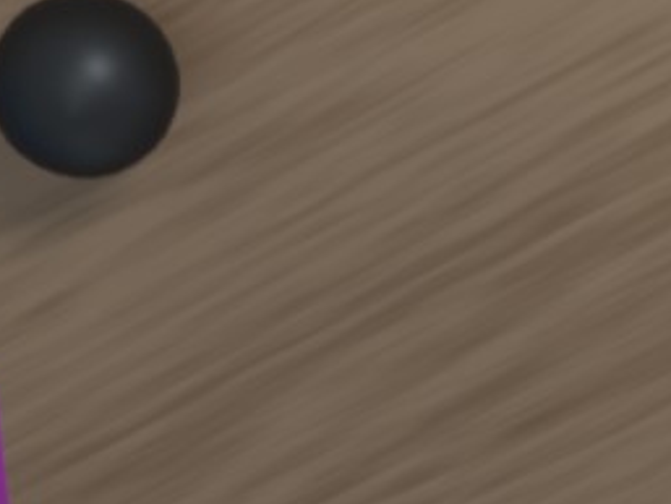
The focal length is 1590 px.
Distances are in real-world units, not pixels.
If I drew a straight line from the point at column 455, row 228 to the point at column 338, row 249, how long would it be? Looks like 2.8 centimeters.
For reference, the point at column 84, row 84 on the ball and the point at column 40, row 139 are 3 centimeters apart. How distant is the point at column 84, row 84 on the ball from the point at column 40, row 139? That's given as 3 centimeters.
